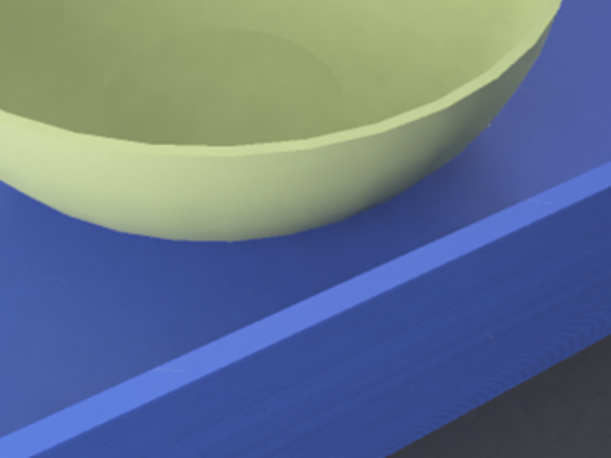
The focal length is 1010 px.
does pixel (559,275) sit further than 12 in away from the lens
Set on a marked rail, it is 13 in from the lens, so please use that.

Yes.

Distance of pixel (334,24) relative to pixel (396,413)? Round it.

The distance from pixel (396,413) to pixel (334,24) is 9 in.

